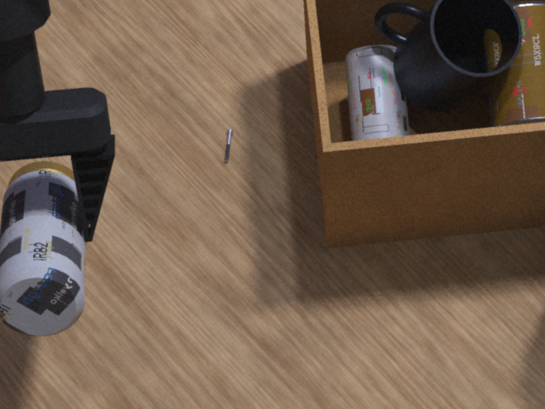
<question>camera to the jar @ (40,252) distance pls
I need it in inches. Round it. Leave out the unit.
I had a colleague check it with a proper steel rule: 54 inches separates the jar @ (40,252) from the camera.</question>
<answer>54</answer>
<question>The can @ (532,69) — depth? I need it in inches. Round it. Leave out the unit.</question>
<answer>62</answer>
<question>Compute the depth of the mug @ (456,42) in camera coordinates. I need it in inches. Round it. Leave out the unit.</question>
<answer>66</answer>
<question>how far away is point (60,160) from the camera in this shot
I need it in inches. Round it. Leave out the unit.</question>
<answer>70</answer>
